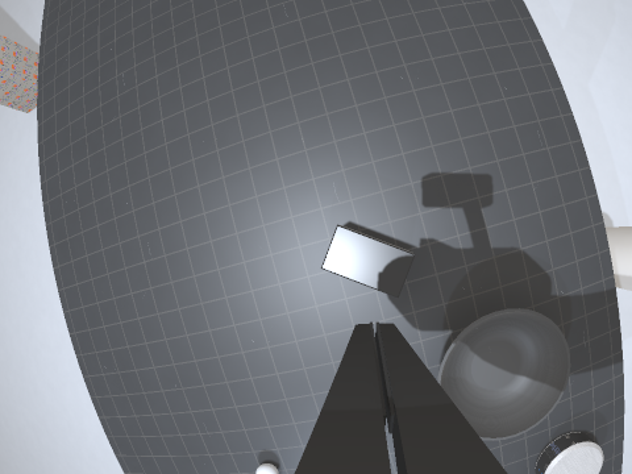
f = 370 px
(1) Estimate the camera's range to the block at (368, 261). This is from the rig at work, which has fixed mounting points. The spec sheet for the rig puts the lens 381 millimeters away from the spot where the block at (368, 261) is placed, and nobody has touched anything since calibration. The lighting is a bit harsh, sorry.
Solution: 381 millimeters
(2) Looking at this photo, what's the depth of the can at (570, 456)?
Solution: 354 millimeters
